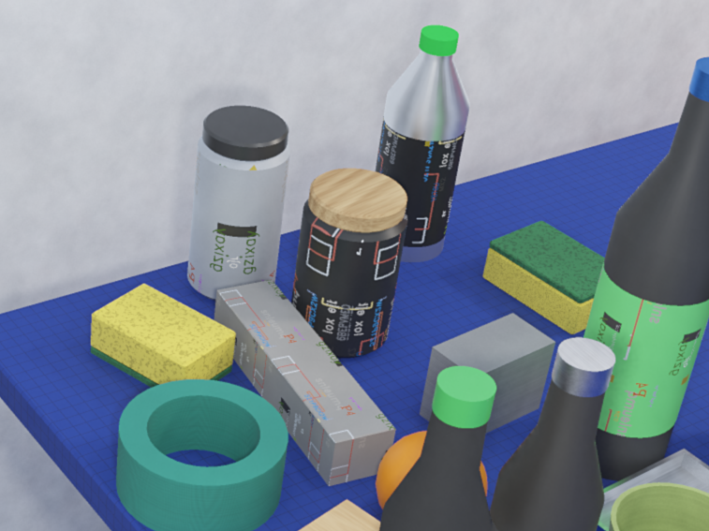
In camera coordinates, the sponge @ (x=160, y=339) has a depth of 114.8 cm.
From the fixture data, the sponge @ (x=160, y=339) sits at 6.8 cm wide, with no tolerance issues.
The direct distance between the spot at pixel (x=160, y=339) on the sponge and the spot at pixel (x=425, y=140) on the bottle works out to 28.5 cm.
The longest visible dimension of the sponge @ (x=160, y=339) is 10.4 cm.
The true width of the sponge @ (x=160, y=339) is 6.8 cm.
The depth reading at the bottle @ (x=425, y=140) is 125.6 cm.
